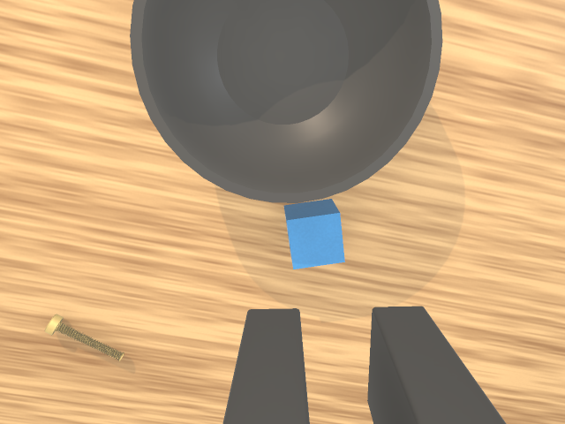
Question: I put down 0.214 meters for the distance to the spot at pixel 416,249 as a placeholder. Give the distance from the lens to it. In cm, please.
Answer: ~17.3 centimeters.

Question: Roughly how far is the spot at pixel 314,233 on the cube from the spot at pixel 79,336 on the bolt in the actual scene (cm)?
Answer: ~10.1 centimeters.

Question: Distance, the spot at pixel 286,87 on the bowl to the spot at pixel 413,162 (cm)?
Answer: ~5.5 centimeters.

